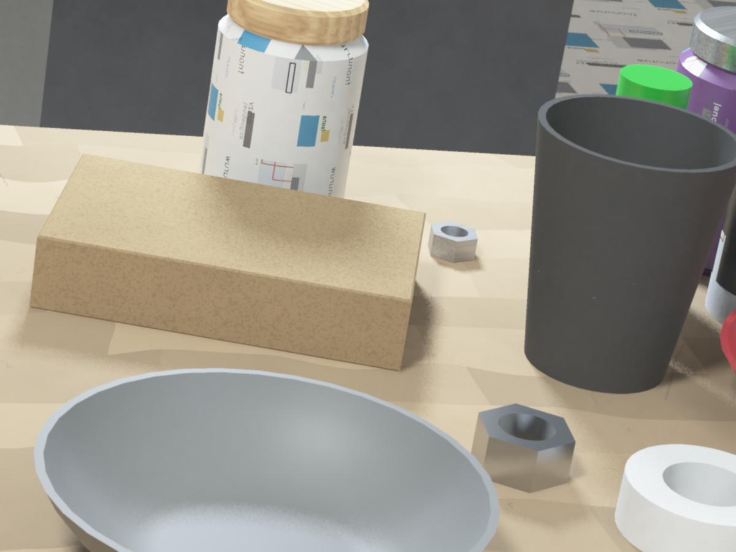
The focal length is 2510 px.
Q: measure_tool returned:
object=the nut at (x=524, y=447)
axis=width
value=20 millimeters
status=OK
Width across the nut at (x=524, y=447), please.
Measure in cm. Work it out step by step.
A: Physical span ≈ 2.0 cm, as given
So the width is 2.0 cm.
